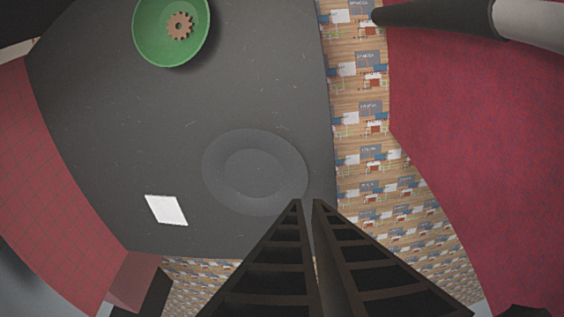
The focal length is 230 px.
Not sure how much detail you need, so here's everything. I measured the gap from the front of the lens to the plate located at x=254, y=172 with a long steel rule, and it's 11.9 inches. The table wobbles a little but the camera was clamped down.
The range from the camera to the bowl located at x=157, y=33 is 8.1 inches.
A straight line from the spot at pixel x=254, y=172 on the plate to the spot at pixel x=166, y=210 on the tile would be 7.5 inches long.
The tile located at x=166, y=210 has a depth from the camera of 14.2 inches.
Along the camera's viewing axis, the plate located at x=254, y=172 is 11.9 inches out.
